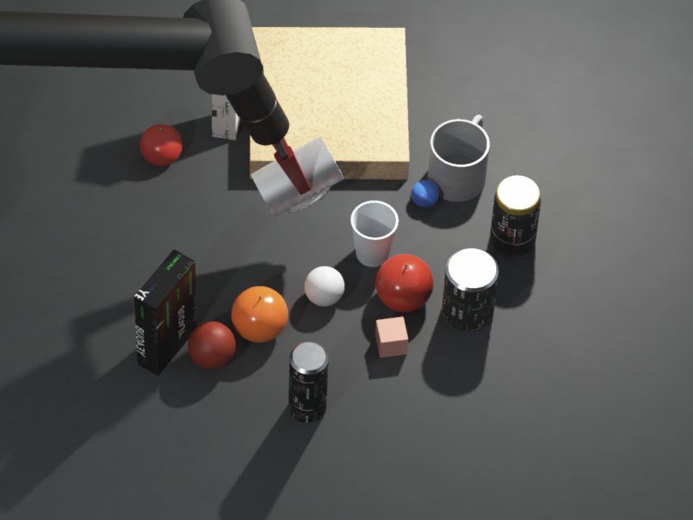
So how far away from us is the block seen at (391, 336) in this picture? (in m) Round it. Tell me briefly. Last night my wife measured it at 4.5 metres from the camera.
Using the given value, 4.5 metres.

